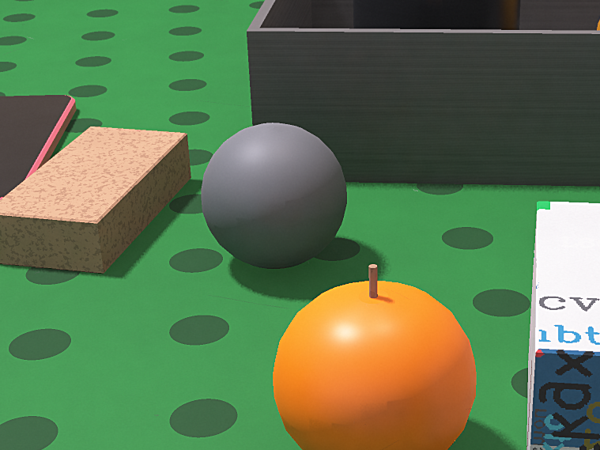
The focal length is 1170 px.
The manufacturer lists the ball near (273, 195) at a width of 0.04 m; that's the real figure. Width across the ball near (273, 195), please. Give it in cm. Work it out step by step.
Physical size = 4.0 cm, as given
Answer: 4.0 cm
